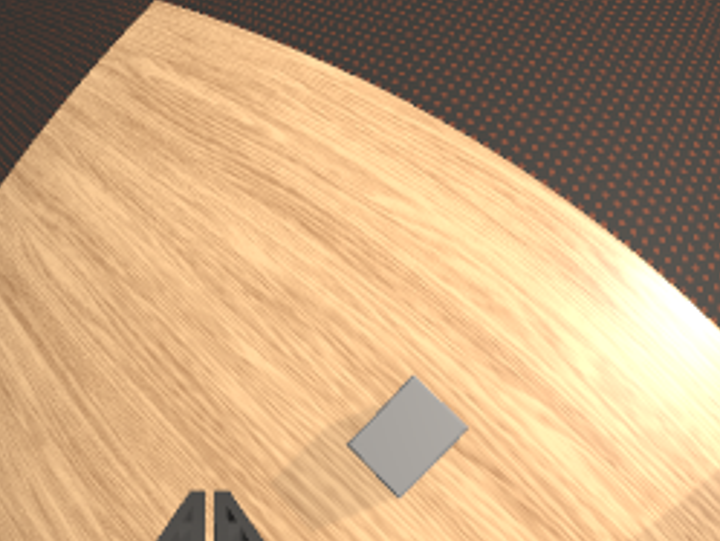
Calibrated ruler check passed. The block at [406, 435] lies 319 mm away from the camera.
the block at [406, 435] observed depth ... 319 mm
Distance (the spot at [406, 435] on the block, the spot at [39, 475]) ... 384 mm
